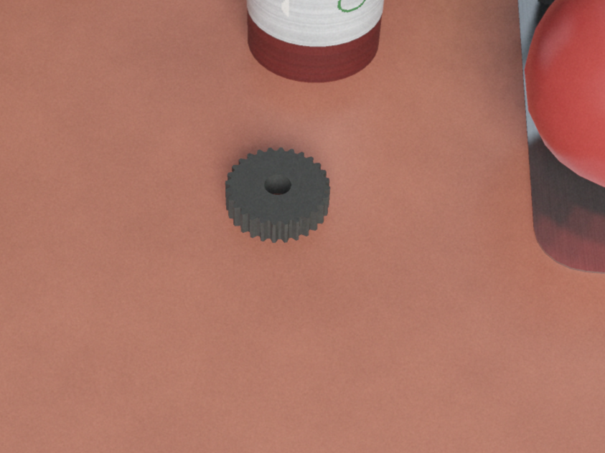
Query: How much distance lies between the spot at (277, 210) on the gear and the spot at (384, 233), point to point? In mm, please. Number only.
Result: 31
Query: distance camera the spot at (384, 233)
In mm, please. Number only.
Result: 293
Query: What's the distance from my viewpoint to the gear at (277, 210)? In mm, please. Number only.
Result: 287
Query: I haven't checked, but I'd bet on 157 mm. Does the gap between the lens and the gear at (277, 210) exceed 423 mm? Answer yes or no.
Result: no
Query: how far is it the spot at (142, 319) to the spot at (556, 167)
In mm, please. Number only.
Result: 129
